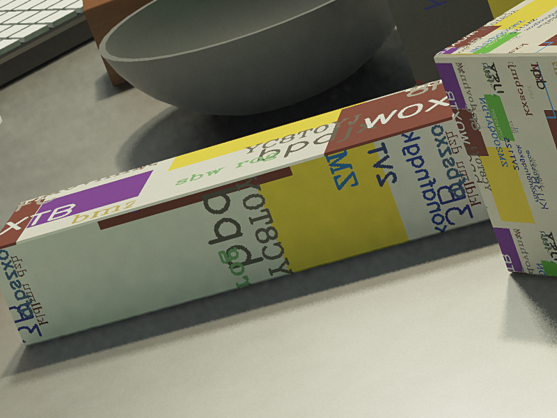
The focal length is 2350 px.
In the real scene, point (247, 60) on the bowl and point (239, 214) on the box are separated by 0.17 m, point to point.
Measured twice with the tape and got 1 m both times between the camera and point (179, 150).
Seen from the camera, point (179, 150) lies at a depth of 1 m.
